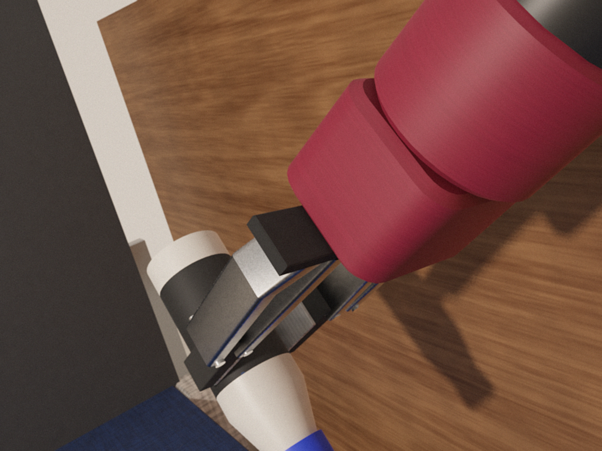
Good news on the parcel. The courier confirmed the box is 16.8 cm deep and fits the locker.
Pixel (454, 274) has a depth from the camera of 42.9 cm.
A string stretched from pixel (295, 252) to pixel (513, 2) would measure 10 cm.
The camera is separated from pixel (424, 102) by 18.8 cm.
